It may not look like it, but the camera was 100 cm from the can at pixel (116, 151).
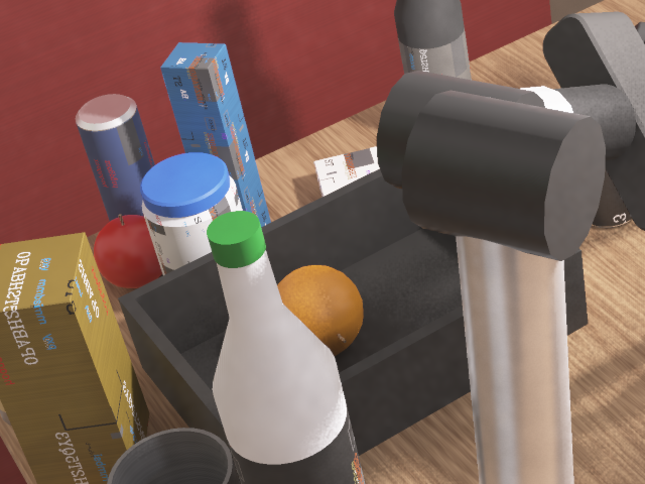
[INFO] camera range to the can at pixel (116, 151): 100 cm
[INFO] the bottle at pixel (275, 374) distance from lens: 67.9 cm
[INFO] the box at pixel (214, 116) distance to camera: 95.7 cm
